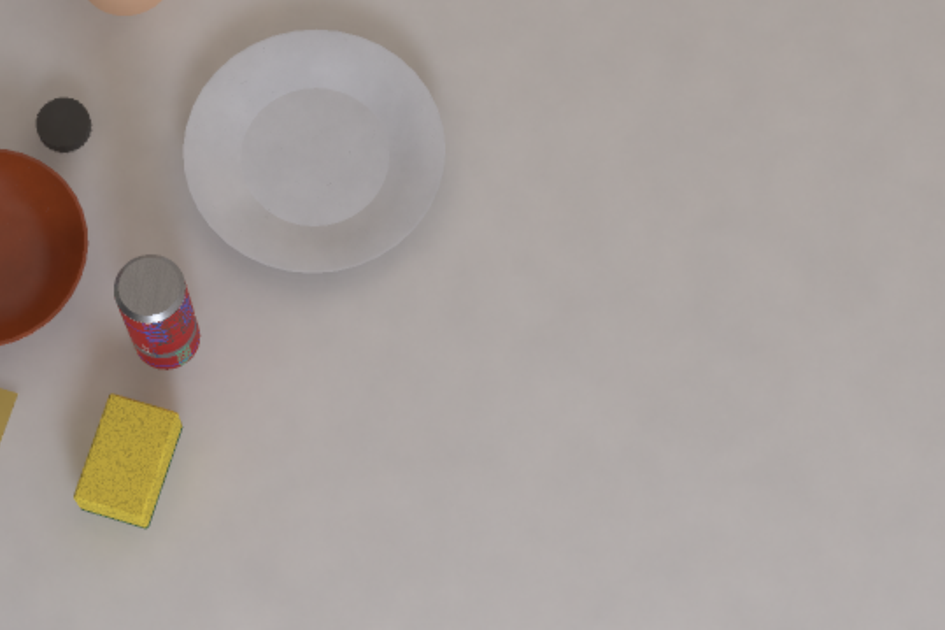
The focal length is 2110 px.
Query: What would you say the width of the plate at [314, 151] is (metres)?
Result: approximately 0.21 meters
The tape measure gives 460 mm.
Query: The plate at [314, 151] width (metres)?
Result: 0.46 meters
